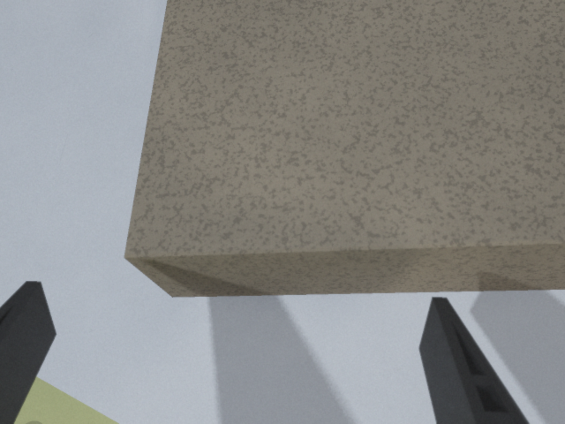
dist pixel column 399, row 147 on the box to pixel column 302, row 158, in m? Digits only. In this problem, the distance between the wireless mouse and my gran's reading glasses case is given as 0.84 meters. 0.029
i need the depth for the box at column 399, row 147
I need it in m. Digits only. 0.152
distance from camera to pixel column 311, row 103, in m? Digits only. 0.164
